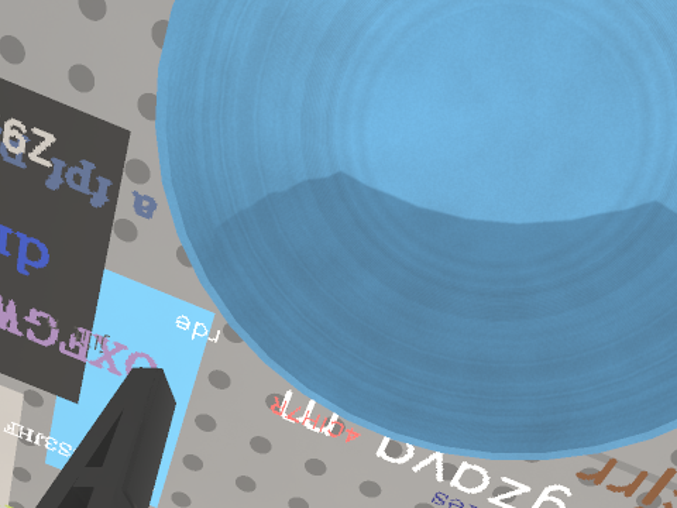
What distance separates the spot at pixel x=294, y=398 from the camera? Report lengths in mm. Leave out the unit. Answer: 282
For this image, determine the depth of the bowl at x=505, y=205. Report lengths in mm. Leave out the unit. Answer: 223
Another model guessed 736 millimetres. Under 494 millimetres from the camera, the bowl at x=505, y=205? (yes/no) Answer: yes
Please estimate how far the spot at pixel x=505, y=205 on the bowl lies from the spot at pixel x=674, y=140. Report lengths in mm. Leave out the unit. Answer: 54
